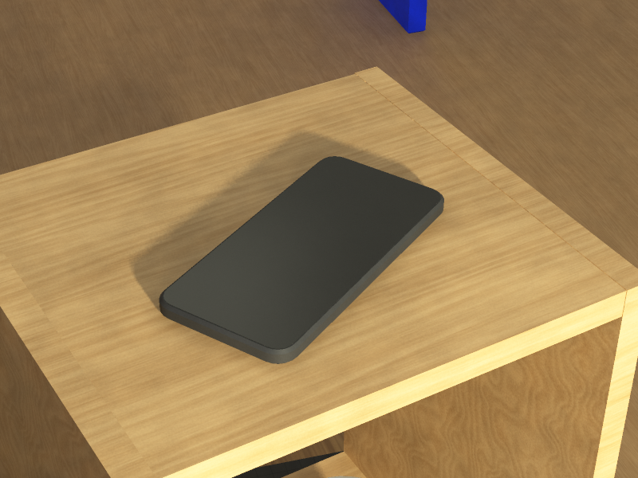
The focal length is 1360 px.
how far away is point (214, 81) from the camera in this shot roughly 281.5 cm
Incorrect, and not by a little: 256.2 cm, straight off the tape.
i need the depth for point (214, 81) 256.2 cm
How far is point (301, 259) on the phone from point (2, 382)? roughly 14.5 cm
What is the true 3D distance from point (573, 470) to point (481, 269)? roughly 12.8 cm
